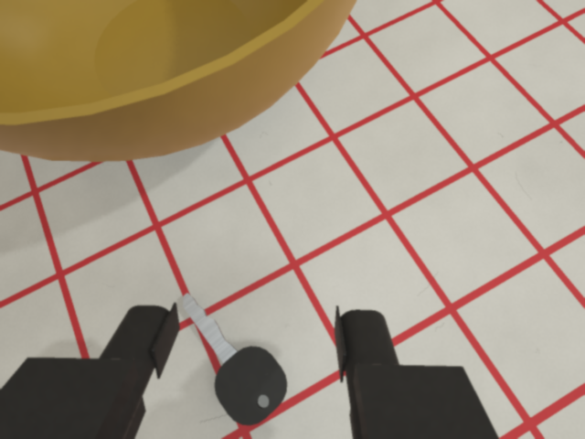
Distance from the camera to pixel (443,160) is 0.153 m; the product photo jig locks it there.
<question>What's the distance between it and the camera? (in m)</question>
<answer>0.153</answer>
